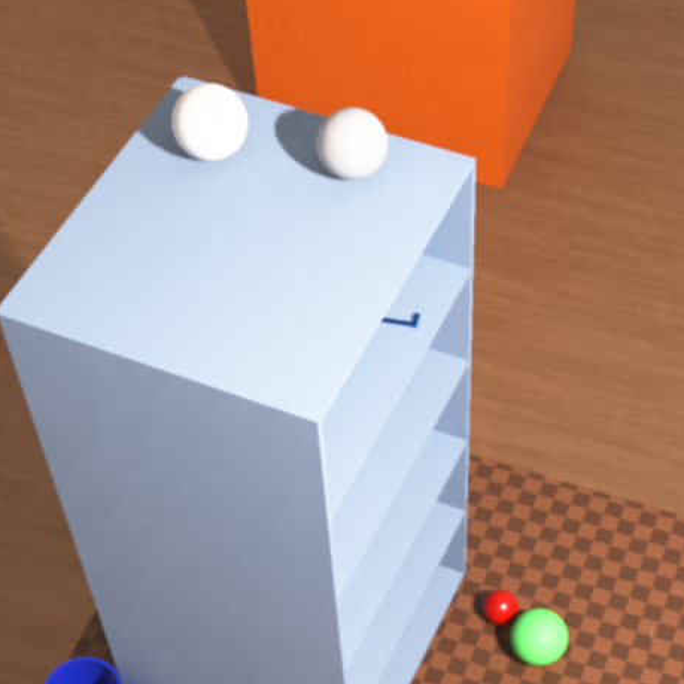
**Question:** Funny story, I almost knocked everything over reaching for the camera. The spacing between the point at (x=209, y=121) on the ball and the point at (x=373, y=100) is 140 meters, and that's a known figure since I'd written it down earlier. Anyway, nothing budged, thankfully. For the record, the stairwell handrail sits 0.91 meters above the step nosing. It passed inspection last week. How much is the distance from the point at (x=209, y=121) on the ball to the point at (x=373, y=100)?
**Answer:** That 140 meters doesn't fit this picture. I'd estimate 2.03 meters.

